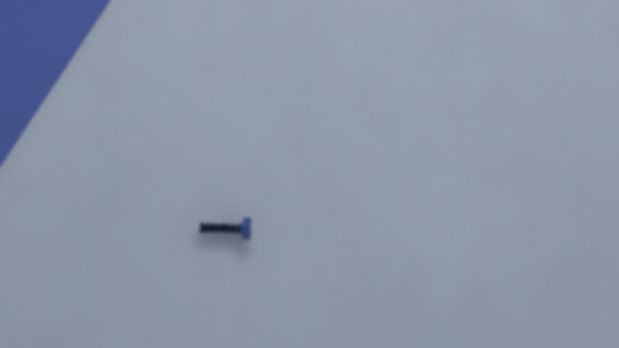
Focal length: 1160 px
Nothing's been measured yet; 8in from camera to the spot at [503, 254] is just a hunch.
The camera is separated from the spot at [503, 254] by 18in.
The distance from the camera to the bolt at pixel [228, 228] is 18in.
